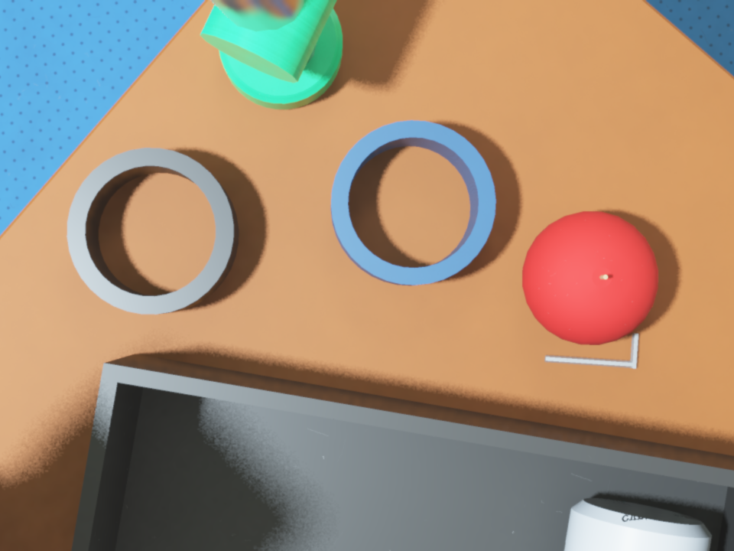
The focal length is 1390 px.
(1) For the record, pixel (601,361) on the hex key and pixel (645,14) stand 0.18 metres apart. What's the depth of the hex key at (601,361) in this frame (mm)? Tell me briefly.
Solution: The hex key at (601,361) has a depth from the camera of 714 mm.
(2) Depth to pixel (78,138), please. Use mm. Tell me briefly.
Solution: Along the camera's viewing axis, pixel (78,138) is 1371 mm out.
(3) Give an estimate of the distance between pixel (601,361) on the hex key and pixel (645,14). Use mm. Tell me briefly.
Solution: Straight-line distance, pixel (601,361) on the hex key to pixel (645,14): 180 mm.
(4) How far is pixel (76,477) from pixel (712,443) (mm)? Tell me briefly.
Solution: Measured point to point, pixel (76,477) and pixel (712,443) are 326 mm apart.
